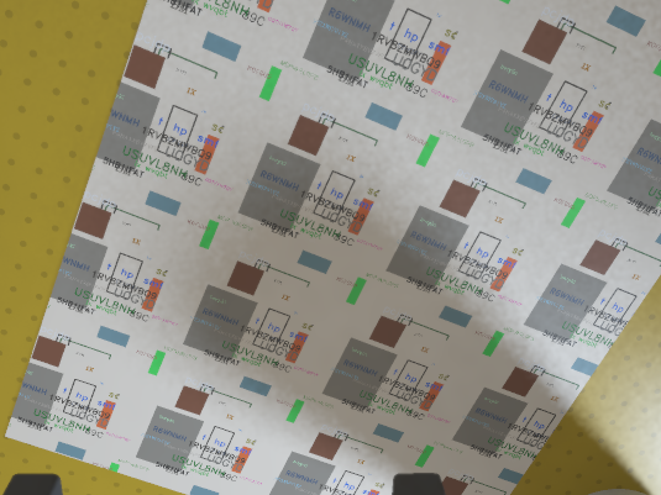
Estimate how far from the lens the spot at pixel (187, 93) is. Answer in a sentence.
It's 0.212 m away.
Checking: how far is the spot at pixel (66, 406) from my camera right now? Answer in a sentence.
The spot at pixel (66, 406) sits about 0.259 m away.
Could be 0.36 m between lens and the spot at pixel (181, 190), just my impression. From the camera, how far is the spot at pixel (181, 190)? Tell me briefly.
About 0.226 m from the camera.
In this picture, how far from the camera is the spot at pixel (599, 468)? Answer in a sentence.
I'd say 0.285 m.
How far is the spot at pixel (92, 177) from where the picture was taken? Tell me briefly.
0.222 m or so.
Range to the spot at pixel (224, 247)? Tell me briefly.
Maybe 0.235 m.
